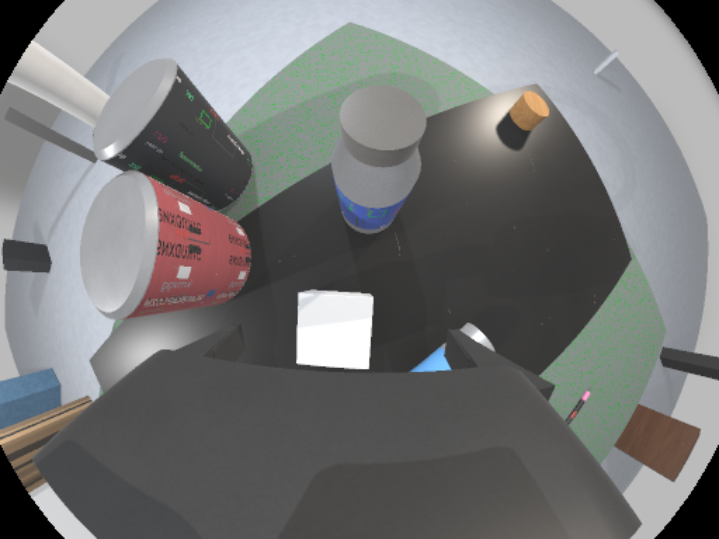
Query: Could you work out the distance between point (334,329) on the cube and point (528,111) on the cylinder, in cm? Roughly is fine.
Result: roughly 26cm
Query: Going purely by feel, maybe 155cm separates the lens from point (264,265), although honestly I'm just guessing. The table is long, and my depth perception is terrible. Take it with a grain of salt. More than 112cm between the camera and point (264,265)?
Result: no
